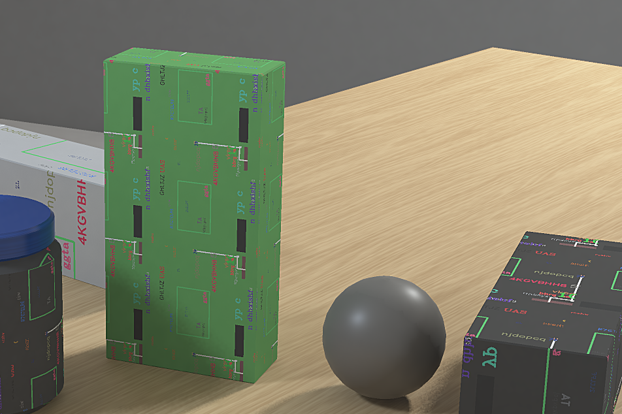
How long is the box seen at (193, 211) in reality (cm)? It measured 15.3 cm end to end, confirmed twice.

15.3 cm, going by the figure you gave.

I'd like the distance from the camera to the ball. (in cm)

The depth is 67.8 cm.

